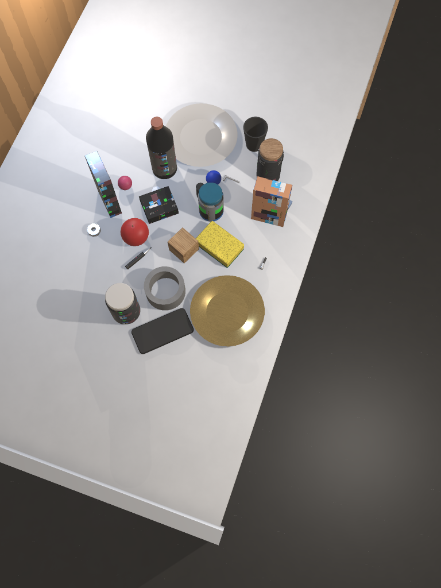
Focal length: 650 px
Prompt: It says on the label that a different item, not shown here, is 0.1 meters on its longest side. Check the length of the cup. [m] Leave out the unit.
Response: 0.09

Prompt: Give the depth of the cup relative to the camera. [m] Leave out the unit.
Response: 1.82

